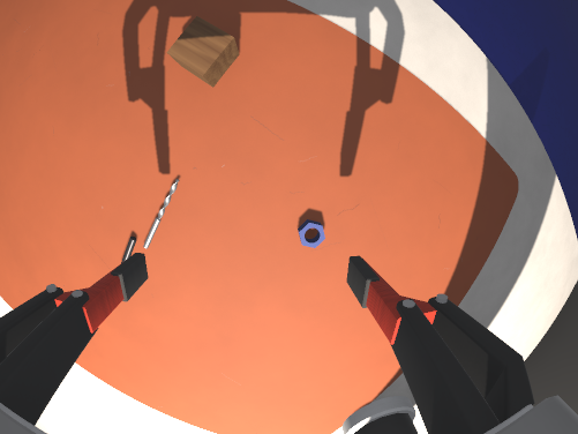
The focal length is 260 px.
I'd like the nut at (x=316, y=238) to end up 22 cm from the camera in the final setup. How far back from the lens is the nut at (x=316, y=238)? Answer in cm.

18 cm.

